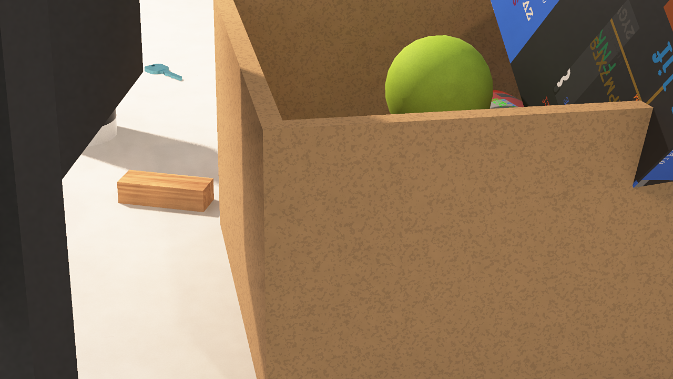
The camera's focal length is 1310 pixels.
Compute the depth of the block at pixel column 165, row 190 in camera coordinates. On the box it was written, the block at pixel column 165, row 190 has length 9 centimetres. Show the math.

Actual size = 9.0 cm (from the question)
Edges: (117, 186), (213, 195)
Size in pixels = sqrt((213 - 117)**2 + (195 - 186)**2) = 96 px
Distance from the camera = focal length * actual size / size in pixels = 1310 * 9.0 / 96 = 122.8 cm
